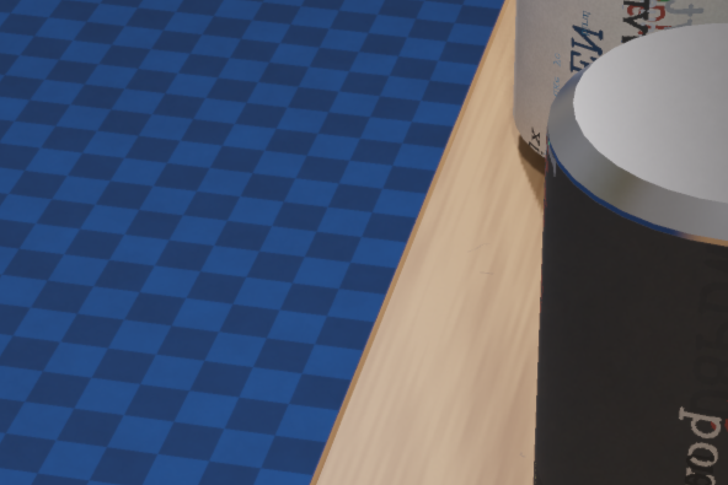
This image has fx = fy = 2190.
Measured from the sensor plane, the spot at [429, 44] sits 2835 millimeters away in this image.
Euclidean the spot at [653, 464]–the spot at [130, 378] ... 1853 millimeters
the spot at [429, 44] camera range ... 2835 millimeters
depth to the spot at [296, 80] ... 2762 millimeters
